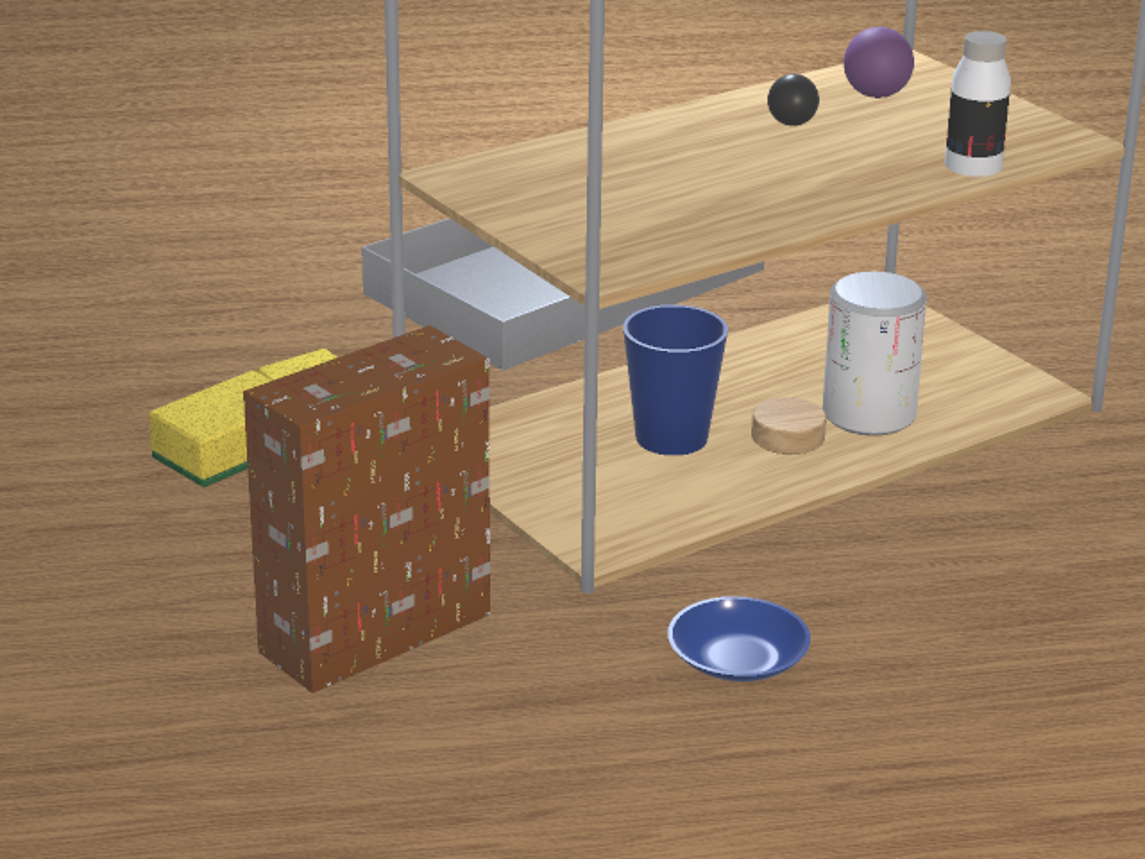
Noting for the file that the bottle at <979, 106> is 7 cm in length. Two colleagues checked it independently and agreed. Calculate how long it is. No need to estimate: it's 7 cm.
